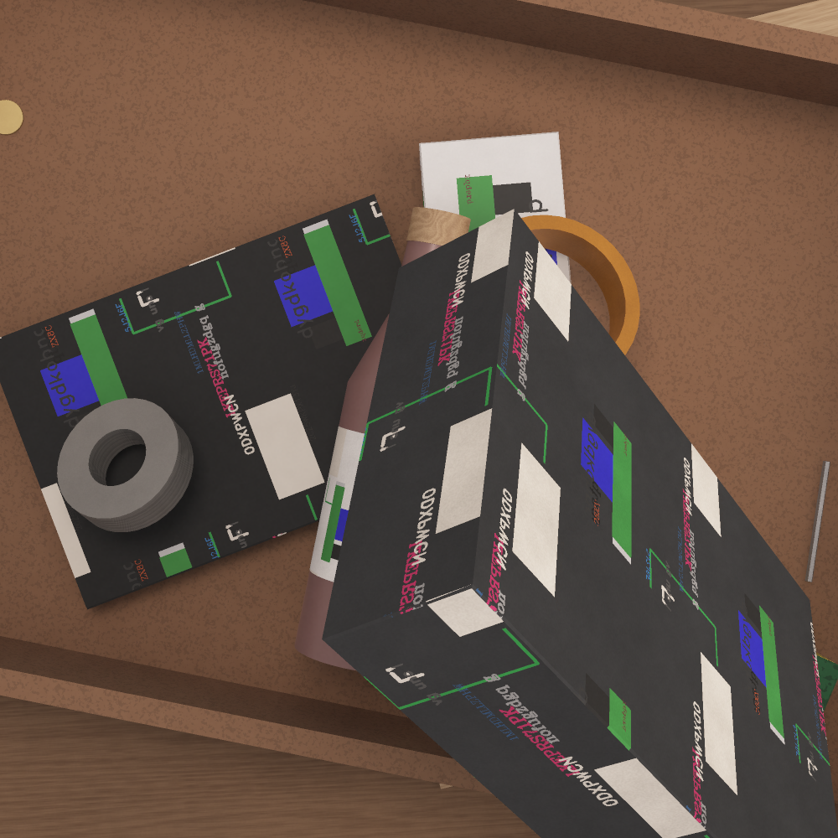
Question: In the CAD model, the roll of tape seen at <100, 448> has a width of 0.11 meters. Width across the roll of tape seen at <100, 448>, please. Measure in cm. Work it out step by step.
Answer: Real size ≈ 11.0 cm (from the question)
No estimate is needed, so the answer is 11.0 cm.
